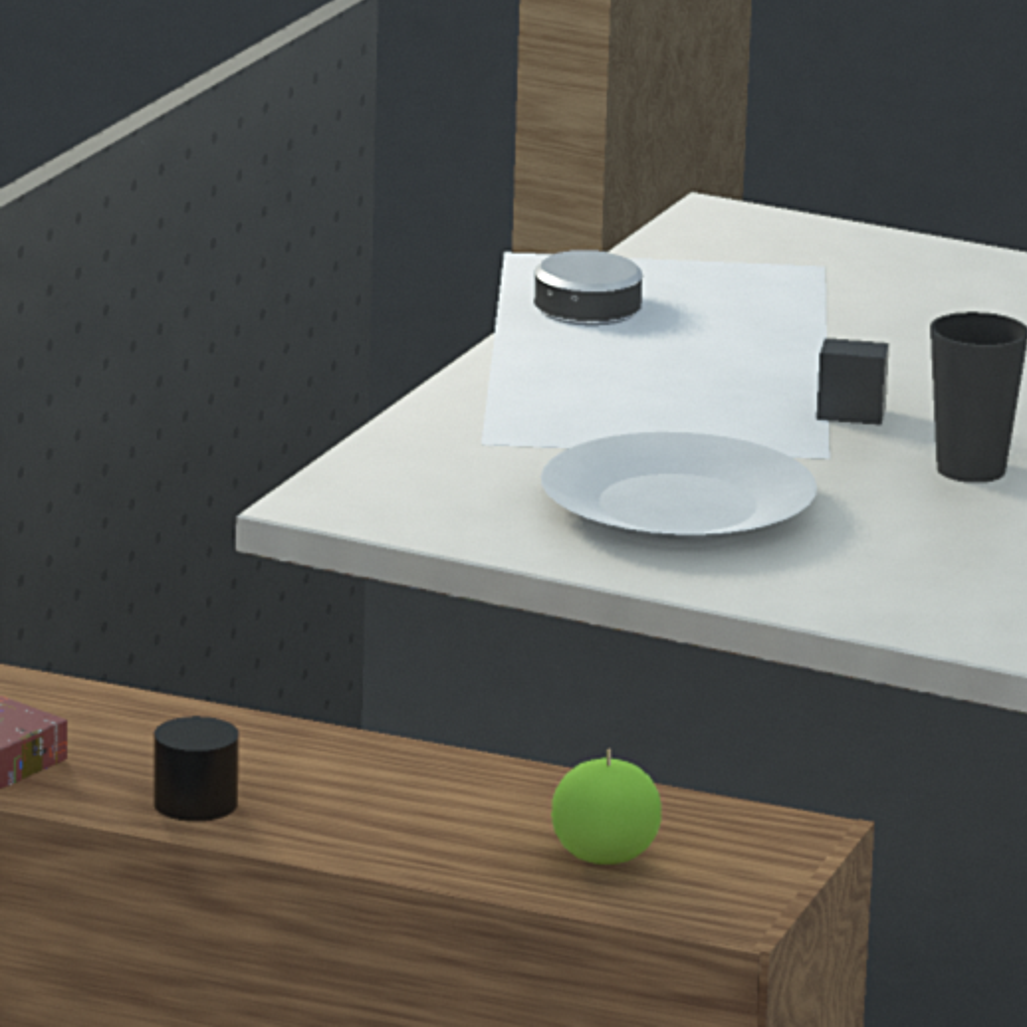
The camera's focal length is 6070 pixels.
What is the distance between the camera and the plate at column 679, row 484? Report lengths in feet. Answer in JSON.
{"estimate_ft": 14.5}
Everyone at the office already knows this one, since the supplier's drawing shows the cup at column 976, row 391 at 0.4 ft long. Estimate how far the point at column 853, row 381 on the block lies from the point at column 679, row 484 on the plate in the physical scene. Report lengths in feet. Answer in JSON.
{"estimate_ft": 0.6}
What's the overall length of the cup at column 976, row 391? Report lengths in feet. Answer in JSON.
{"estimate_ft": 0.4}
